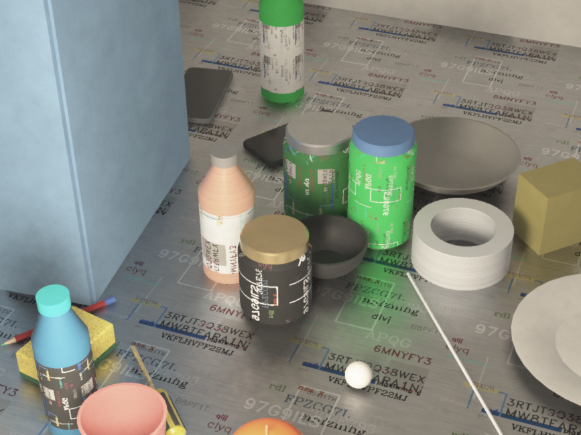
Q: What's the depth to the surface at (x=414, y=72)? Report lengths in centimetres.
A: around 166 centimeters
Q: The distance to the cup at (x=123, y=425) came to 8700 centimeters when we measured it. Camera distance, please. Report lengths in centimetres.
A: I think there's been a mix-up: it looks like 102.4 centimeters, not 8700 centimeters.
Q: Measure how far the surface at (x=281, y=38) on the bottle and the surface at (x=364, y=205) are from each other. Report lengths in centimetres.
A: around 36.5 centimeters
